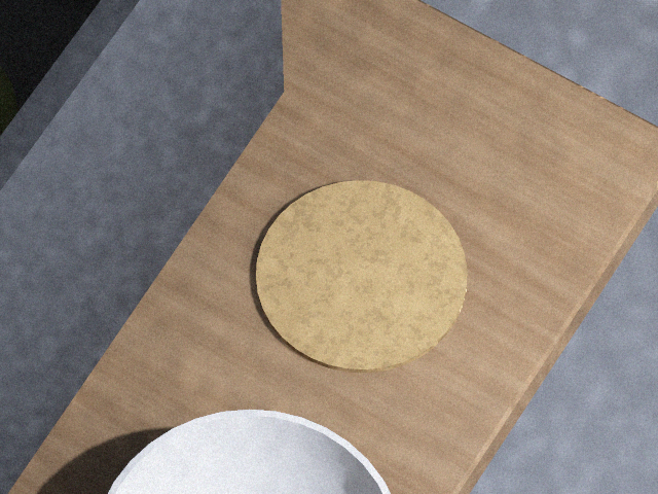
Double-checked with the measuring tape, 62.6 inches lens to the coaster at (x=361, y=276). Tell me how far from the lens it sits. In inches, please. 62.6
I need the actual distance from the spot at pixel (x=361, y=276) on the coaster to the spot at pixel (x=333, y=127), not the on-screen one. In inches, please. 4.4
